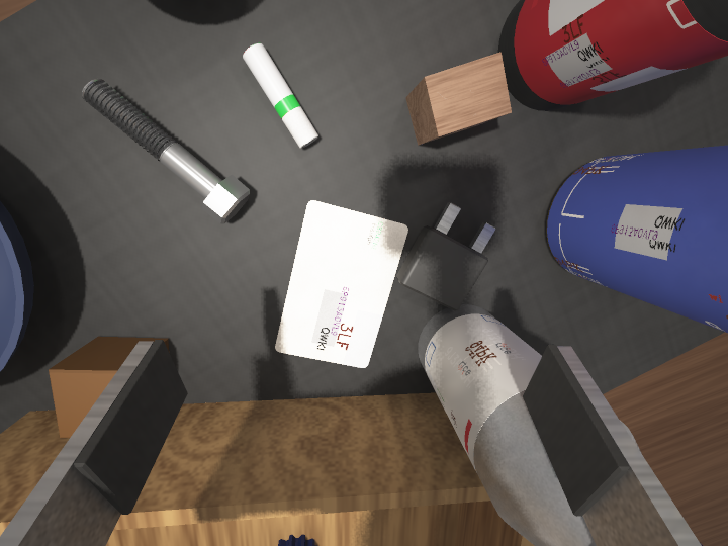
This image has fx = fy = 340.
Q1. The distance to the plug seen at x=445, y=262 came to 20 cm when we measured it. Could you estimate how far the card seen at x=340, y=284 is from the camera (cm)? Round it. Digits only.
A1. 21

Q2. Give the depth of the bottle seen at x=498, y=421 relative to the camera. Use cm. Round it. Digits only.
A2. 13

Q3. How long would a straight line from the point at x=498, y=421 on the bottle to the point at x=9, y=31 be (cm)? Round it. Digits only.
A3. 29

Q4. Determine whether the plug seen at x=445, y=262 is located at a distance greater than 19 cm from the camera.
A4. Yes.

